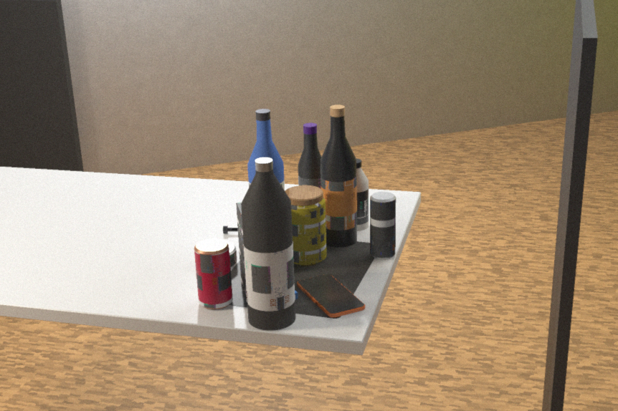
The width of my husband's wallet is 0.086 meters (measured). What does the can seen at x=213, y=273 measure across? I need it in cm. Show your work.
Distance ≈ 176.4 cm
Edges: (196, 275), (230, 272)
Size in the image = sqrt((230 - 196)^2 + (275 - 272)^2) = 34 px
Focal length ≈ 940 px
Physical size = distance * size in the image / focal length = 176.4 * 34 / 940 = 6.4 cm
